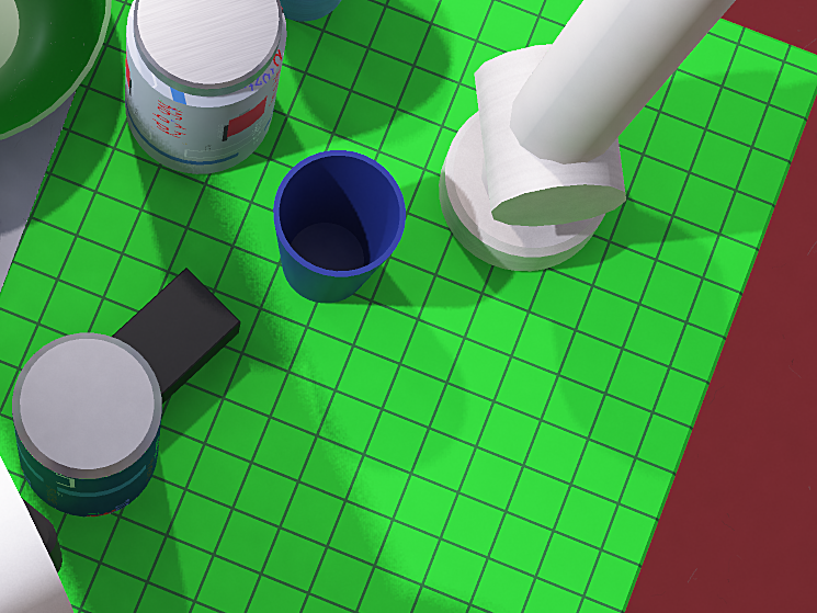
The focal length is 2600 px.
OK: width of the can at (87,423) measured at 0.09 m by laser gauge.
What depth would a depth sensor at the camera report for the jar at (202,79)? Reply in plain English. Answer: The camera is 1.62 m from the jar at (202,79).
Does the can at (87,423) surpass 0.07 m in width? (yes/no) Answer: Yes.
